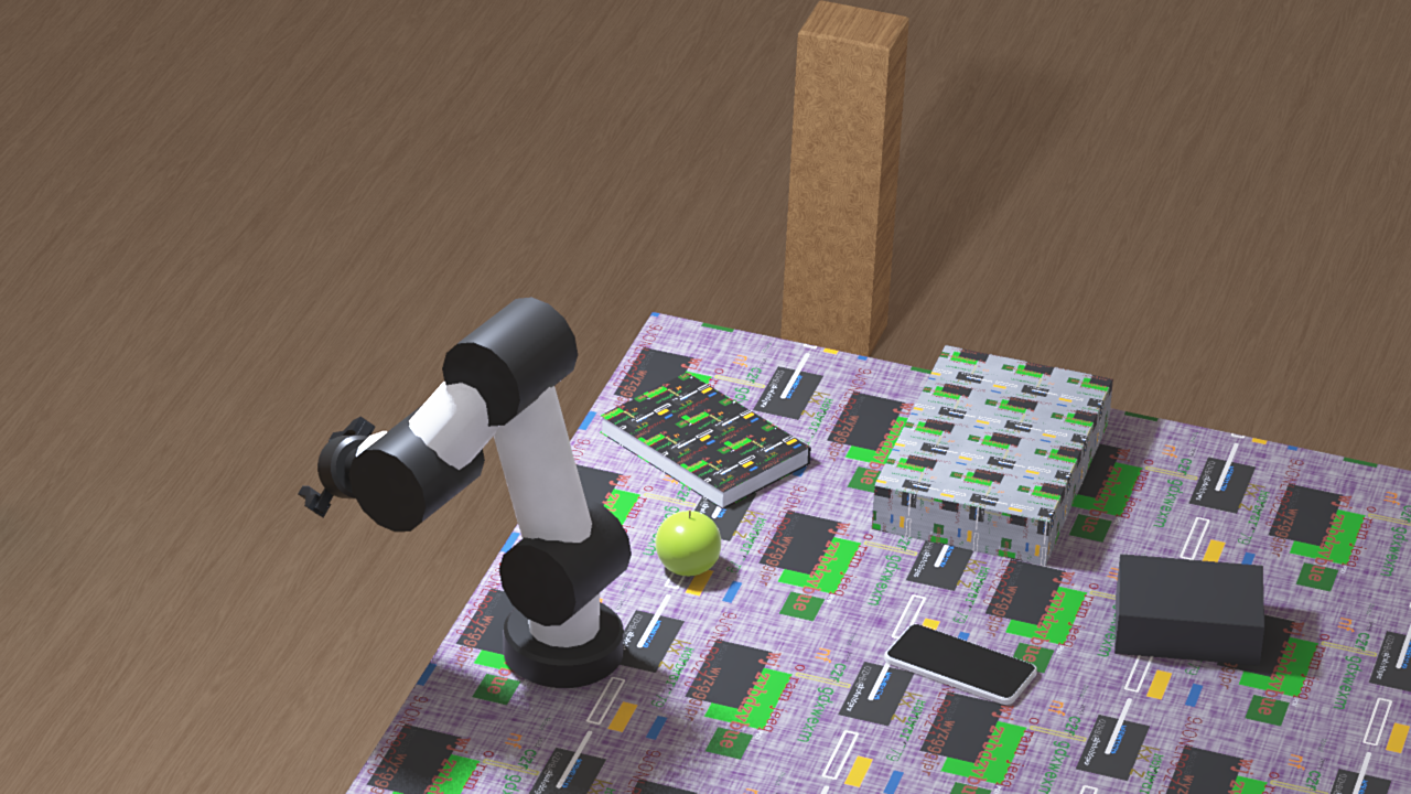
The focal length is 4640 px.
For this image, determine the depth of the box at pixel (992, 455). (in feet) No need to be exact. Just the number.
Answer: 16
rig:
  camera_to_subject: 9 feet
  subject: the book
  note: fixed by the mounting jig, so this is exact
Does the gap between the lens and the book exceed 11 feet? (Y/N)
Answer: N
